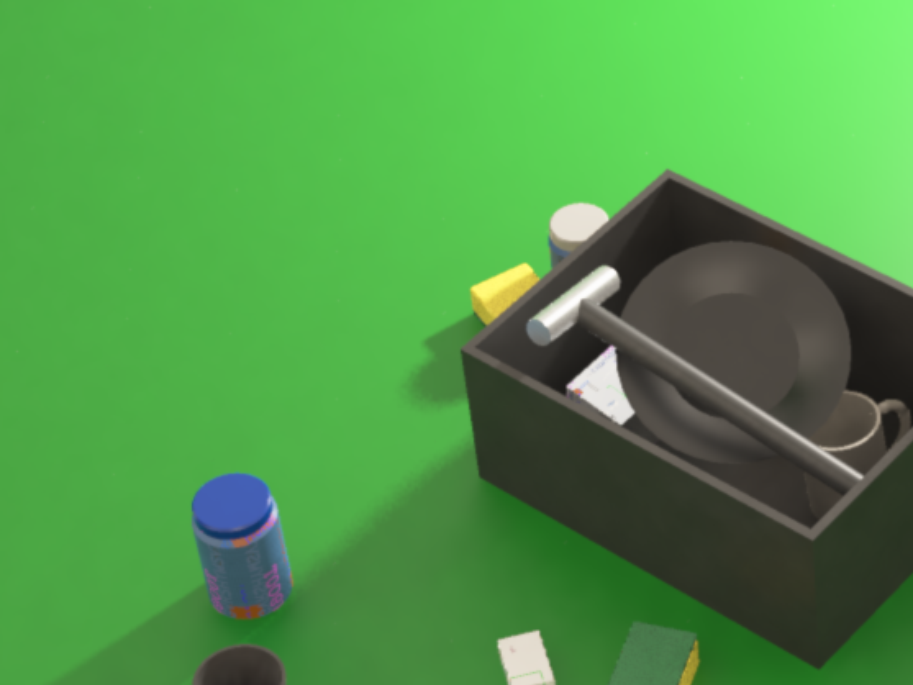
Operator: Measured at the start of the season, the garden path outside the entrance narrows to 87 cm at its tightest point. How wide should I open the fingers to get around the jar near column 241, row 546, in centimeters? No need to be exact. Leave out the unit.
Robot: 7
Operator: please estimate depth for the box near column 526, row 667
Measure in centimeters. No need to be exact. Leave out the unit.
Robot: 294
